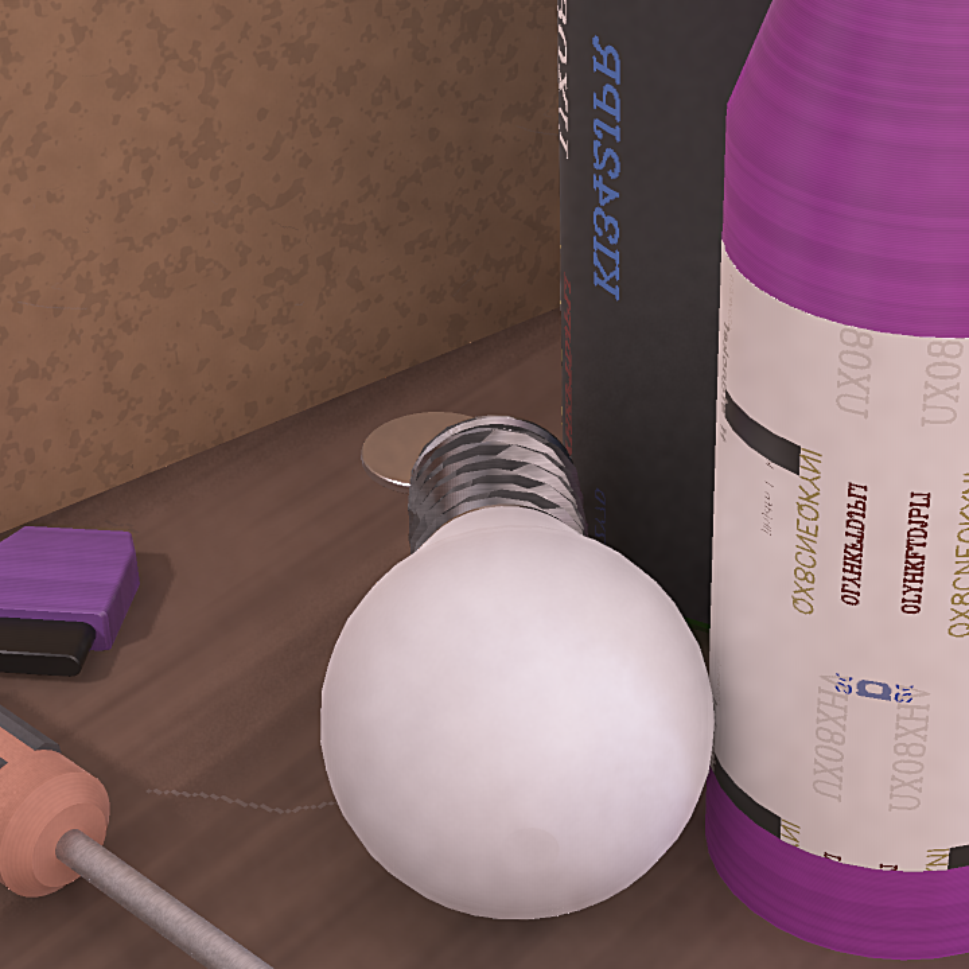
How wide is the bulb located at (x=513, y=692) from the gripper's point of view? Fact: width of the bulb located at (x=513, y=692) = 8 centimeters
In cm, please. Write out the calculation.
Physical span: about 8.0 cm (from the question)
There's nothing to calculate: the width is 8.0 cm.
